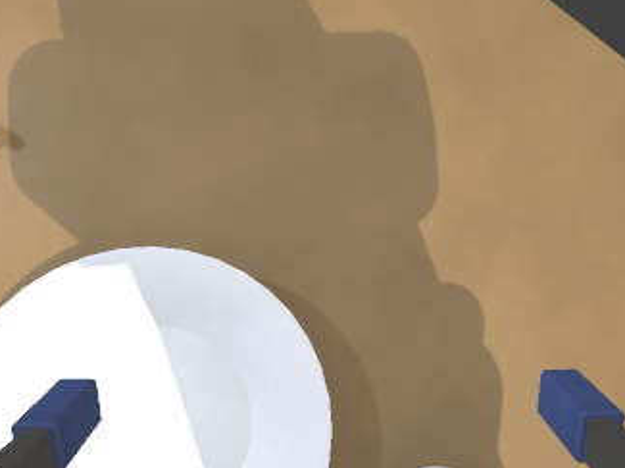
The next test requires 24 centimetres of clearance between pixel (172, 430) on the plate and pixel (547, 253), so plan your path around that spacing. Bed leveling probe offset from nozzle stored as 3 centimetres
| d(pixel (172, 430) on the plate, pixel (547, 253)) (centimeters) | 19.6 |
